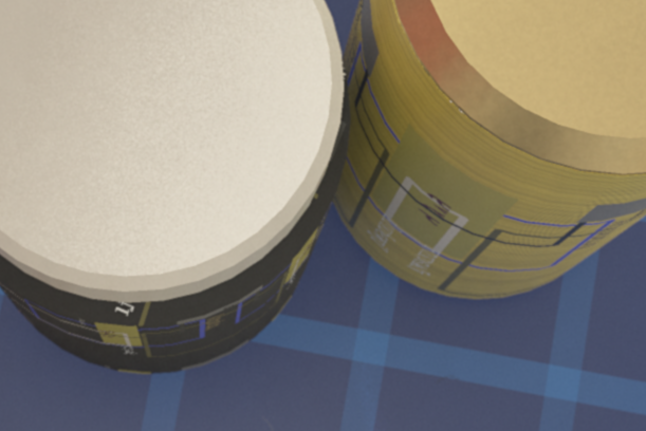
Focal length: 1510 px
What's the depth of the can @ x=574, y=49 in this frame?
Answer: 21.3cm
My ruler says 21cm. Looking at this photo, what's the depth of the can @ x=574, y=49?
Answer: 21cm
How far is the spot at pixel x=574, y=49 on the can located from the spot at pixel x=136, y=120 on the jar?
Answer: 6.4cm
